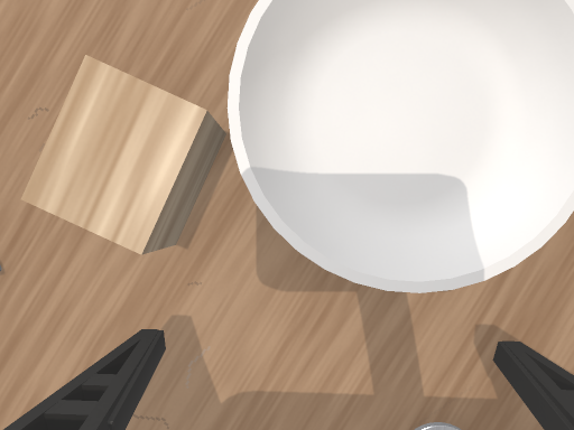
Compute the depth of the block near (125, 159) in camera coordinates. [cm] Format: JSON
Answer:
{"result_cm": 8.3}
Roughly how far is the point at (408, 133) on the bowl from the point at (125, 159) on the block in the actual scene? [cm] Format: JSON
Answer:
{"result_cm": 7.9}
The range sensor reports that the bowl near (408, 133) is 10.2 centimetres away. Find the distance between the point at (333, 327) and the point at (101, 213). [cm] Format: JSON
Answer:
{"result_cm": 7.3}
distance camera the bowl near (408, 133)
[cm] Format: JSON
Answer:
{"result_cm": 10.2}
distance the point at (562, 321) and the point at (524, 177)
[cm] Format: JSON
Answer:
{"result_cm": 4.8}
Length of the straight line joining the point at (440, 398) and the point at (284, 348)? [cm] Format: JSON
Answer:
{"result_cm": 5.1}
